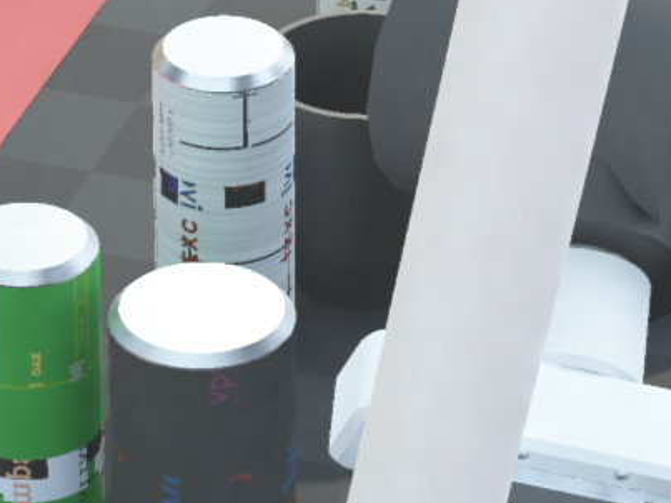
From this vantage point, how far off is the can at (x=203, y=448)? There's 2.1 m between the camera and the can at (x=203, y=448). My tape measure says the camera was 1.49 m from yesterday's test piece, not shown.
That's given as 2.1 m.

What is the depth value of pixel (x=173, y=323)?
2.1 m from the camera.

